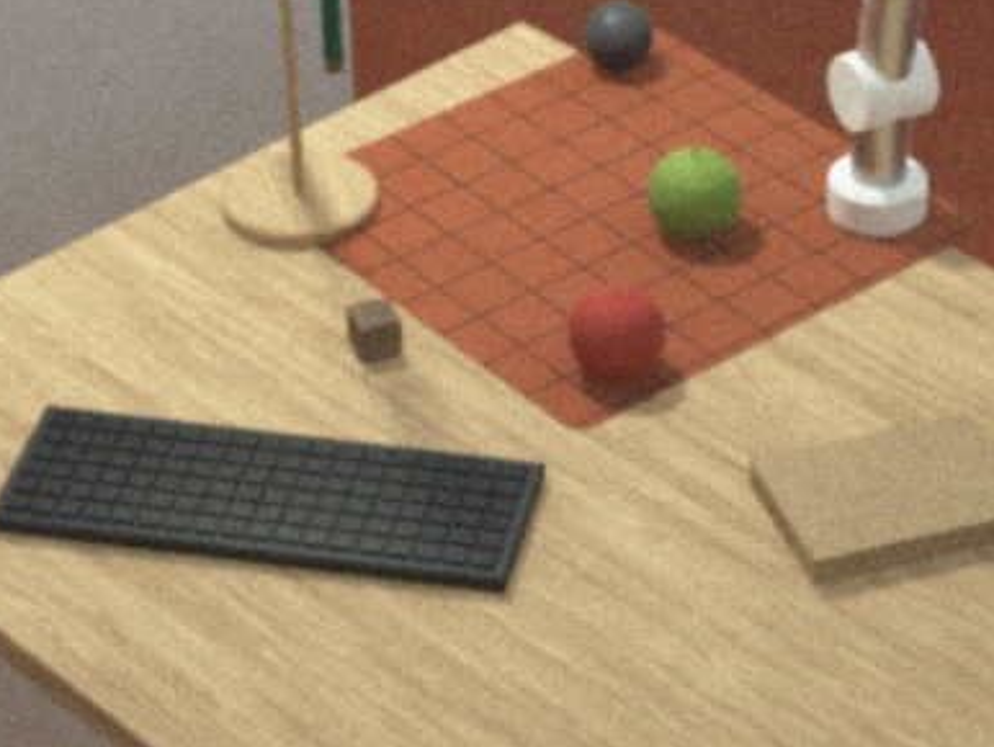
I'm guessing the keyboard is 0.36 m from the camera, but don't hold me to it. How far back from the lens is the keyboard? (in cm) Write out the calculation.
Actual size ≈ 35.5 cm
Edge pixels: (14, 468), (526, 528)
Size in pixels = √((526 − 14)² + (528 − 468)²) = 516 px
Focal length ≈ 3380 px
Distance from the camera = focal length × actual size ÷ size in pixels = 3380 × 35.5 ÷ 516 = 232.5 cm
